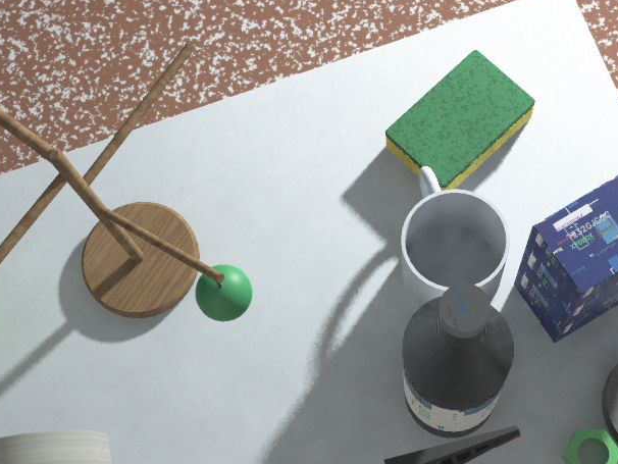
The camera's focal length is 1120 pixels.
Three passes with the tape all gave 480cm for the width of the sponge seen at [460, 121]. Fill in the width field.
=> 480cm can't be right. It looks like about 7.9cm.
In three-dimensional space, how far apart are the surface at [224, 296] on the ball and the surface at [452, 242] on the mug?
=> ~25.9cm
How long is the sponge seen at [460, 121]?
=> ~11.8cm
